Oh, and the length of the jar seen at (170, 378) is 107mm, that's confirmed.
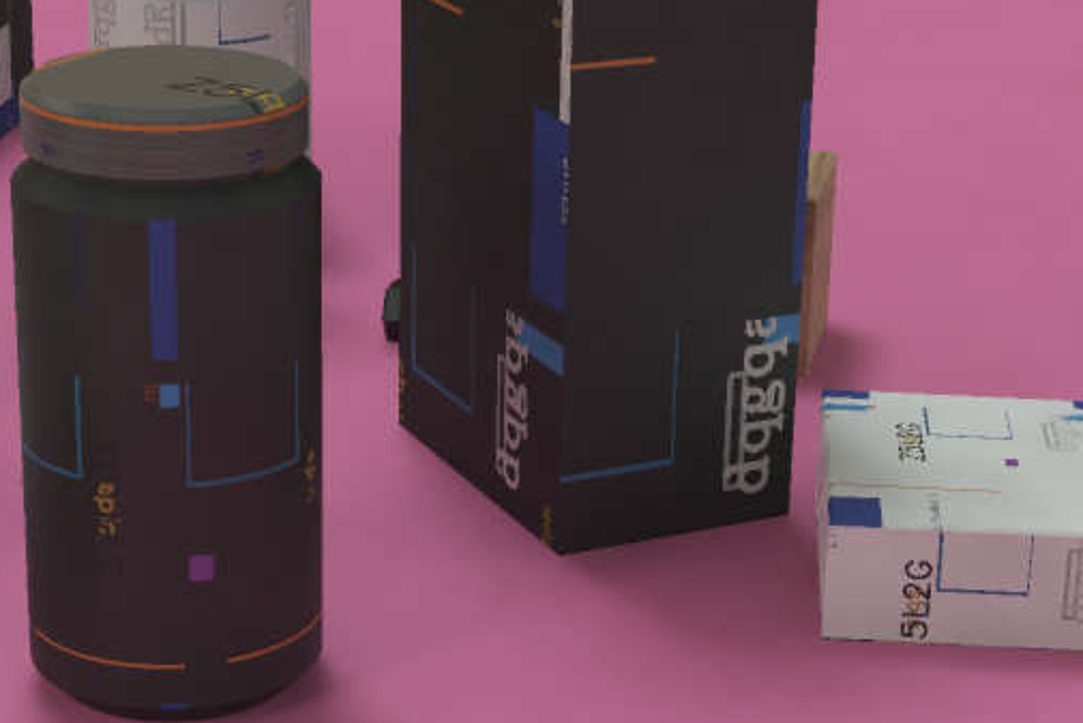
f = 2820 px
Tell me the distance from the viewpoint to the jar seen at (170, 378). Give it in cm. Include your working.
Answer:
Actual size = 10.7 cm (your figure)
Opposite edges: (165, 45), (169, 721)
Size in the image = sqrt((169 - 165)^2 + (721 - 45)^2) = 676 px
Depth = focal length * actual size / size in the image = 2820 * 10.7 / 676 = 44.6 cm
